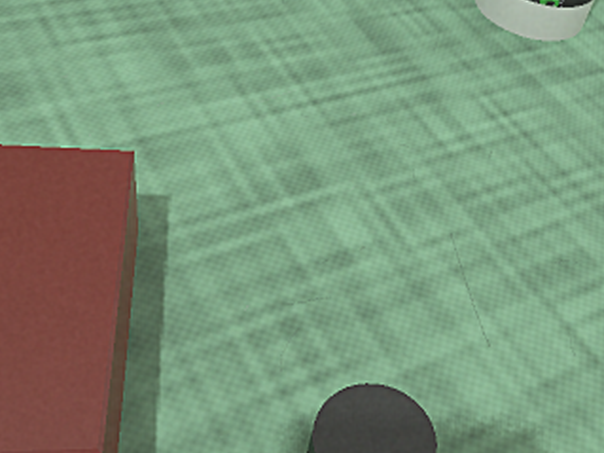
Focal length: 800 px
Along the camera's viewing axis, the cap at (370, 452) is 164mm out.
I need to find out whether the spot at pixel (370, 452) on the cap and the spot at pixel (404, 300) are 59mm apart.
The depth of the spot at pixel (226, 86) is 261mm.
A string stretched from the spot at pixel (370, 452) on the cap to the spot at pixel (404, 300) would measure 54mm.
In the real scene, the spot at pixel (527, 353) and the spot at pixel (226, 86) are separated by 128mm, point to point.
